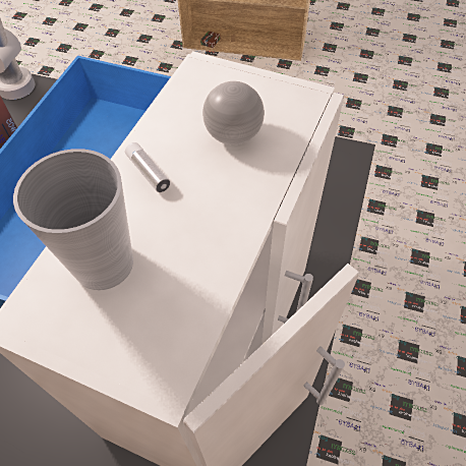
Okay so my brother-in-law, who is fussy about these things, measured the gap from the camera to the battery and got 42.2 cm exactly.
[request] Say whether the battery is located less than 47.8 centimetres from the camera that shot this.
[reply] Yes
